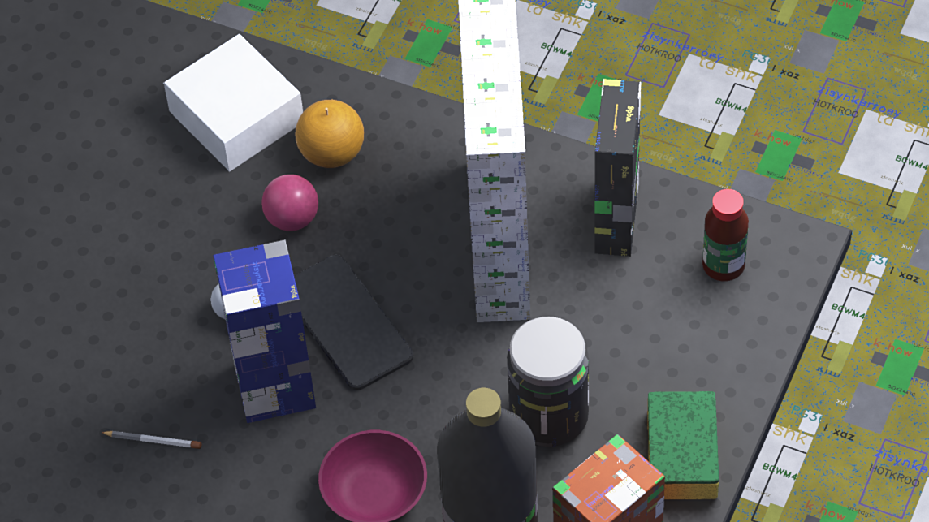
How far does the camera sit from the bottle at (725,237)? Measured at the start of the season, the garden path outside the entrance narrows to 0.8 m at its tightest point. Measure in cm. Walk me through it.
Actual size: about 4.3 cm
Edges: (704, 233), (747, 236)
Size in pixels = sqrt((747 - 704)^2 + (236 - 233)^2) = 43 px
Focal length: about 2800 px
Depth = focal length * actual size / size in pixels = 2800 * 4.3 / 43 = 280.0 cm
